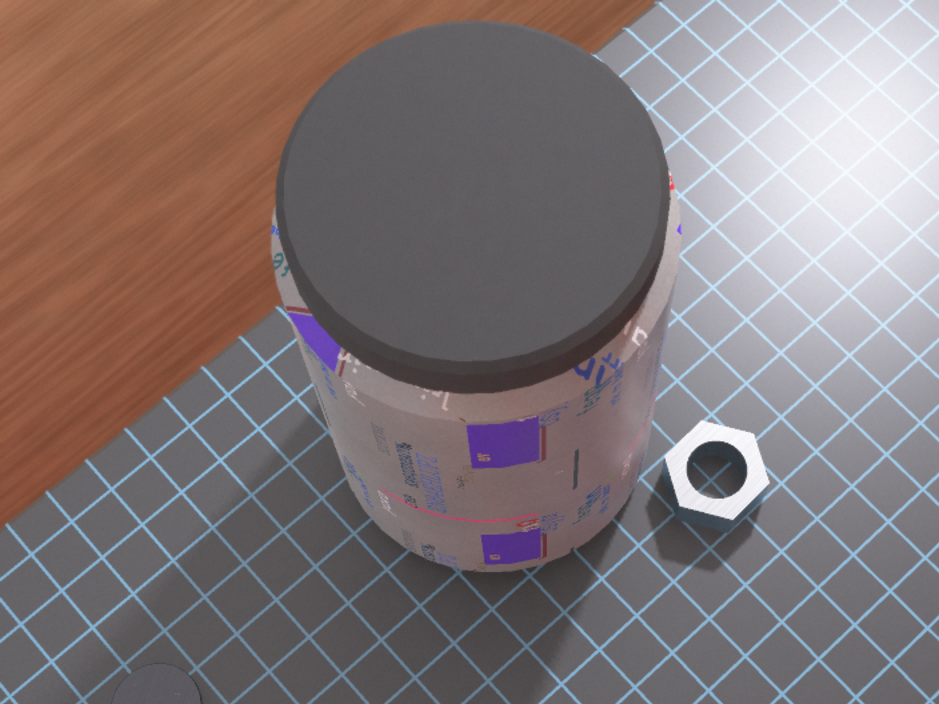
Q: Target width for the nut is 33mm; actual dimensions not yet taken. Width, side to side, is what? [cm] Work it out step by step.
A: Distance ≈ 47.2 cm
Edge pixels: (663, 464), (766, 489)
Size in pixels = √((766 − 663)² + (489 − 464)²) = 106 px
Focal length ≈ 1720 px
Physical size = distance × size in pixels / focal length = 47.2 × 106 / 1720 = 2.9 cm
